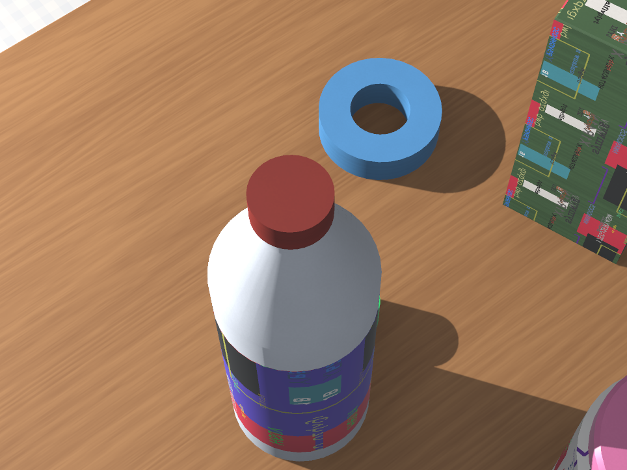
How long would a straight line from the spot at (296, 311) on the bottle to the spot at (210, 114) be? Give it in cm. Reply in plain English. Measured in 3D, the distance from the spot at (296, 311) on the bottle to the spot at (210, 114) is 25.1 cm.
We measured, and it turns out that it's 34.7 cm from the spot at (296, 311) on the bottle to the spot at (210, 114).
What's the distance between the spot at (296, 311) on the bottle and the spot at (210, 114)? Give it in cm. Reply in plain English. The direct distance between the spot at (296, 311) on the bottle and the spot at (210, 114) works out to 34.7 cm.
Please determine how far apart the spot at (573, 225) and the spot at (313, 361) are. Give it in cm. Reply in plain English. Measured point to point, the spot at (573, 225) and the spot at (313, 361) are 29.1 cm apart.
